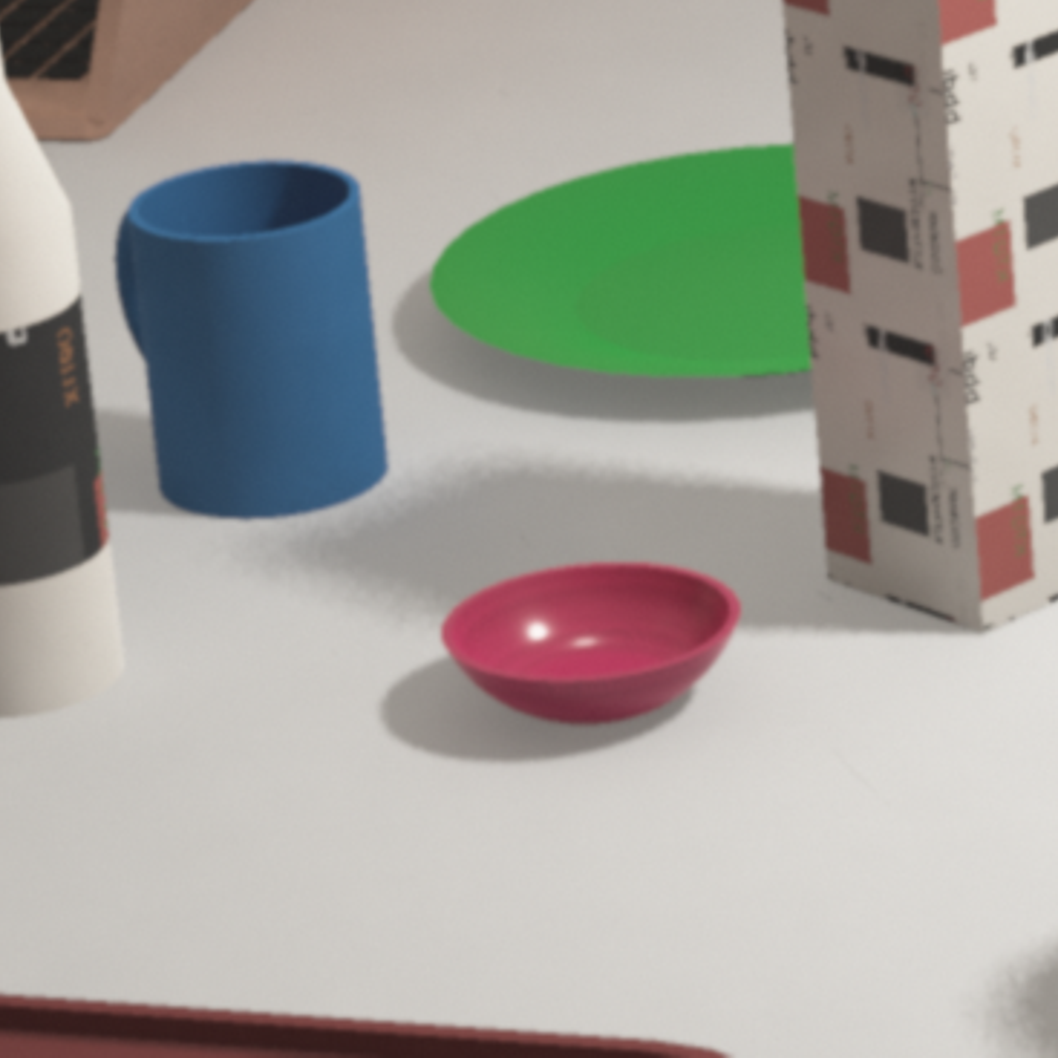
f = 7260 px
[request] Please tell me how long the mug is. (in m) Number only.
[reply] 0.11
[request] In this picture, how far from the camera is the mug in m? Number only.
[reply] 2.15
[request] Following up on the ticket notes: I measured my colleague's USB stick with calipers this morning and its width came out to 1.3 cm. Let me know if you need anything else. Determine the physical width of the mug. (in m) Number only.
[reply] 0.07
